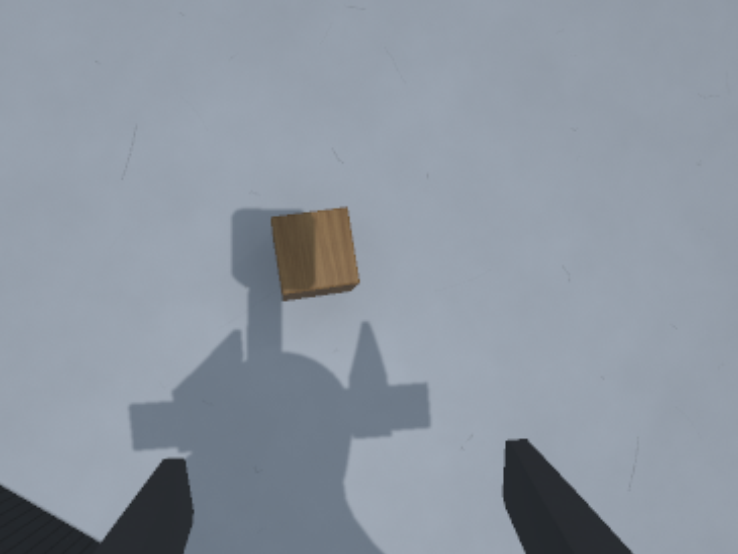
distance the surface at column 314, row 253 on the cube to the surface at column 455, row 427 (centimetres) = 13.2
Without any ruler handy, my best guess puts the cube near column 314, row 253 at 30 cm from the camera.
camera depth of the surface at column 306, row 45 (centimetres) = 35.2
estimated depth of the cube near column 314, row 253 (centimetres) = 29.5
